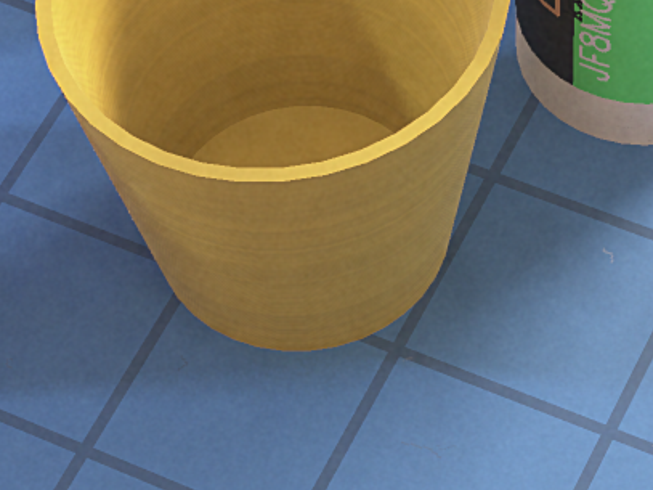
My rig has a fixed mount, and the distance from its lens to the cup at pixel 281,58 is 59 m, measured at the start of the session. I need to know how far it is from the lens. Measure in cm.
59 m can't be right. It looks like about 59 cm.
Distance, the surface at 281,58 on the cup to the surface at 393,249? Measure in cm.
~6.9 cm
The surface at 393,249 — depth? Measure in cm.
~53.9 cm
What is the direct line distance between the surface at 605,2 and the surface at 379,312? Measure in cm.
~7.8 cm
